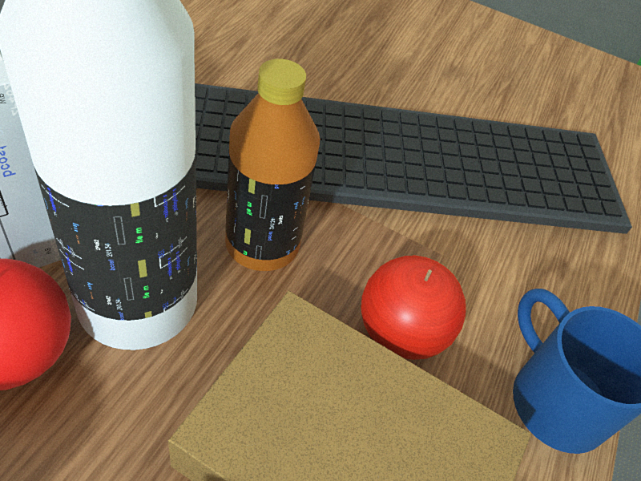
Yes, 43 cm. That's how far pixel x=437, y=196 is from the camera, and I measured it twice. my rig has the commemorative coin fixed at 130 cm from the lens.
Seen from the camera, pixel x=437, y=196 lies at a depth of 43 cm.
